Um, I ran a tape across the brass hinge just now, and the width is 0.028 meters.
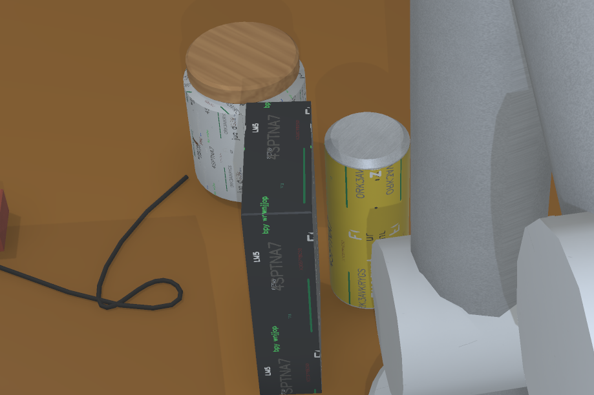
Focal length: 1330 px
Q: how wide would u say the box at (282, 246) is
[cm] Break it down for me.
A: Depth ≈ 75.0 cm
Opposite edges: (244, 250), (318, 246)
Size in the image = √((318 − 244)² + (250 − 246)²) = 74 px
True size = depth × size in the image / focal length = 75.0 × 74 / 1330 = 4.2 cm
